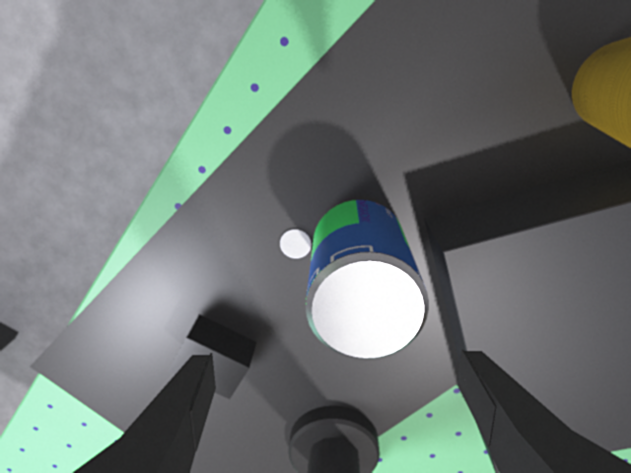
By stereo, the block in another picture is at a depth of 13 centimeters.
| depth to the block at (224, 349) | 37 centimeters |
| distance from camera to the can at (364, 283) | 25 centimeters |
